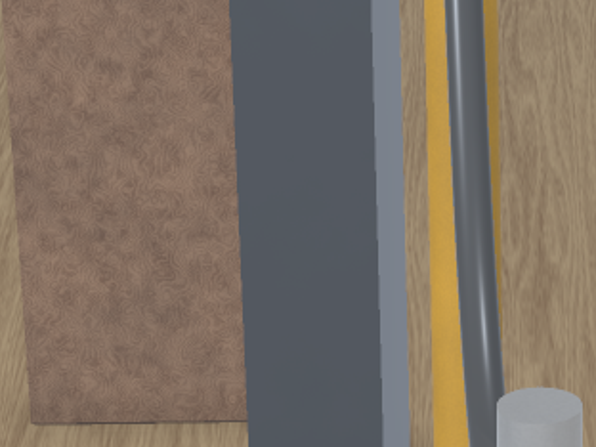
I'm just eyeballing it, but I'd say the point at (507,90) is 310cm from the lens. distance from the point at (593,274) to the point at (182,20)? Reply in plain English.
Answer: Approximately 60.5cm.
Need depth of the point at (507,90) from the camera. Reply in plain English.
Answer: About 383.2cm from the camera.
